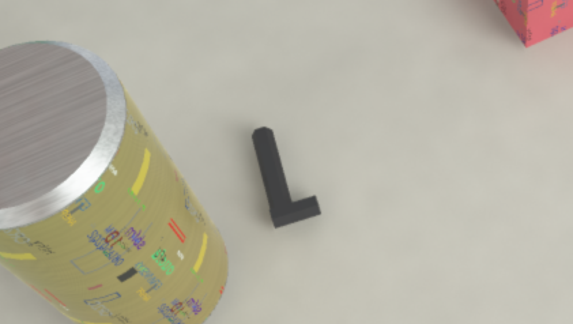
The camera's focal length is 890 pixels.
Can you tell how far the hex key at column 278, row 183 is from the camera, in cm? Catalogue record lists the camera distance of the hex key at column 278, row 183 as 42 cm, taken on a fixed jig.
42 cm
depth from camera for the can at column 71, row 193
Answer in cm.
29 cm
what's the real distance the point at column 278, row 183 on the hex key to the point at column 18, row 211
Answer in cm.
15.3 cm
